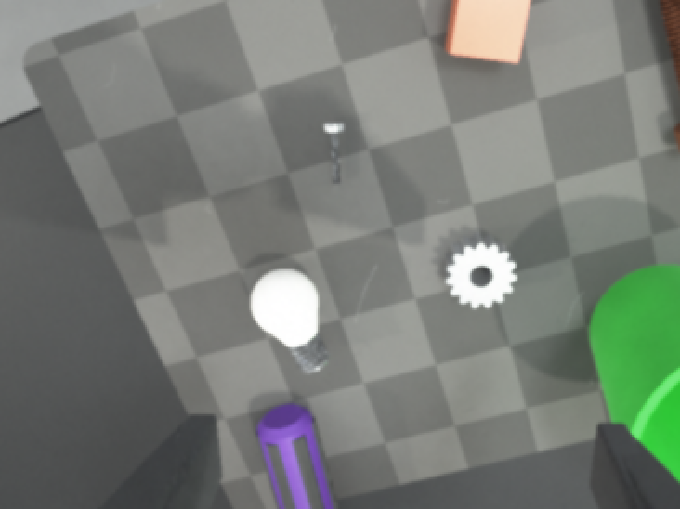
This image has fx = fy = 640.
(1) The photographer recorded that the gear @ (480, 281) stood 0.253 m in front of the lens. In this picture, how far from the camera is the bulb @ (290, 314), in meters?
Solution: ~0.245 m
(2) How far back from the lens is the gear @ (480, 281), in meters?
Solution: 0.253 m
